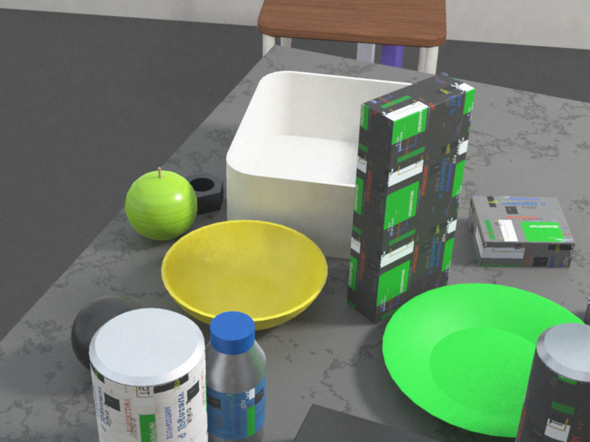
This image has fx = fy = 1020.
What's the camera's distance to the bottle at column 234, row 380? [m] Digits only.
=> 0.684
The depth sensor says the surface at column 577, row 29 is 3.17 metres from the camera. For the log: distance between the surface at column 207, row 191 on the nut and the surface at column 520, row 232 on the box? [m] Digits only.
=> 0.278
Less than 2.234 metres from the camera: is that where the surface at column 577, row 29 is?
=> No.
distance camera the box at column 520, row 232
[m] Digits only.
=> 0.867
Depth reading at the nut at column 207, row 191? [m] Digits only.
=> 0.919
